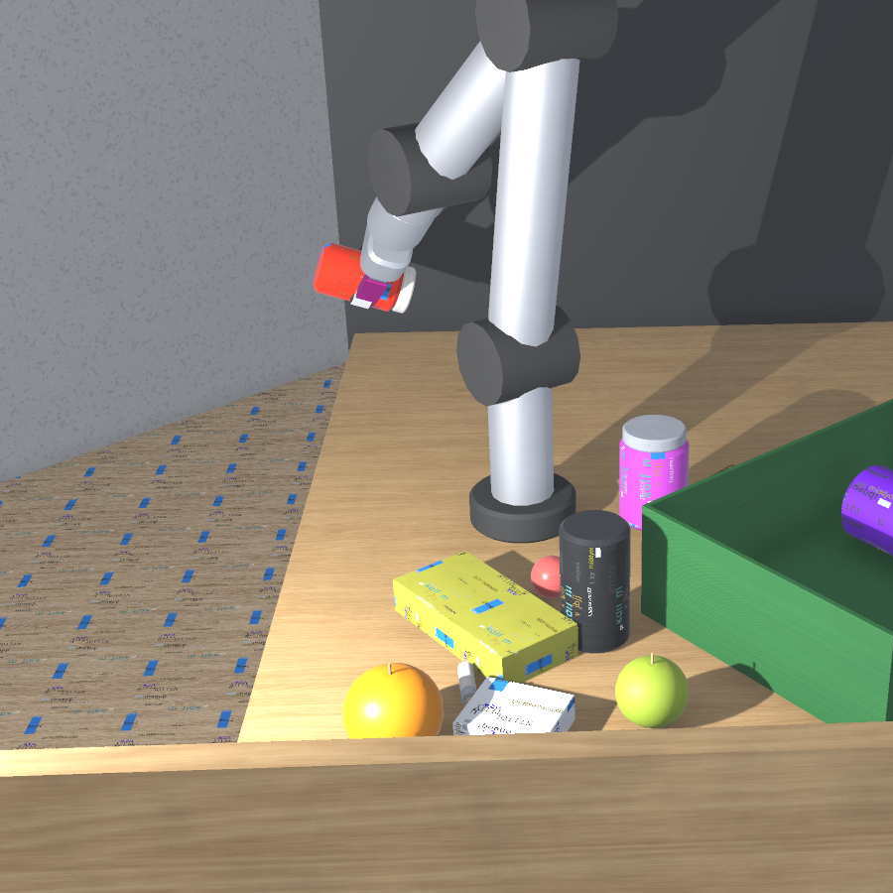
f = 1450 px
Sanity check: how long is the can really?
approximately 0.4 feet
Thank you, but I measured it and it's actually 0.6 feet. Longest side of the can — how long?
0.6 feet
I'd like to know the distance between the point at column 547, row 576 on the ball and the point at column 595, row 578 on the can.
approximately 0.5 feet
